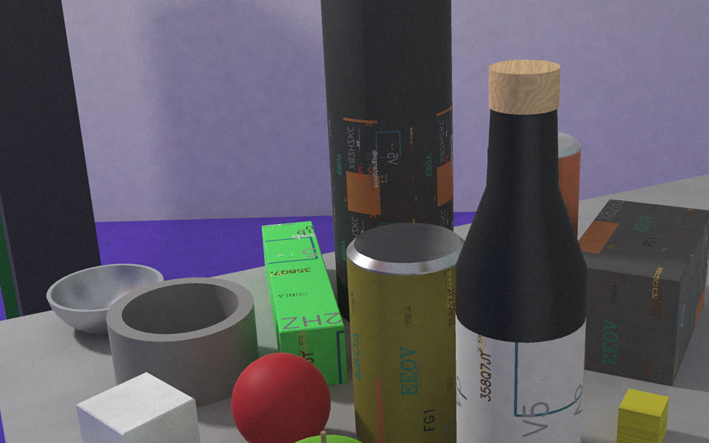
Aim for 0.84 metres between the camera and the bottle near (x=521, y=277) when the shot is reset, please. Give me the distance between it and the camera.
Around 0.413 metres.
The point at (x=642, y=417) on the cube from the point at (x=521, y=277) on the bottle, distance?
I'd say 0.171 metres.
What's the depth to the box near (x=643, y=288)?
0.586 metres, roughly.
